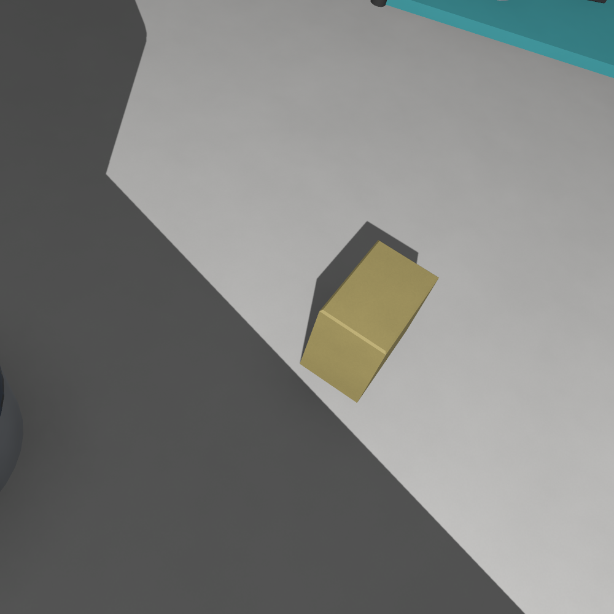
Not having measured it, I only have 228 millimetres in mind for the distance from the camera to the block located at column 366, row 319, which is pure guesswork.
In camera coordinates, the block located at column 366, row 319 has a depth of 281 millimetres.
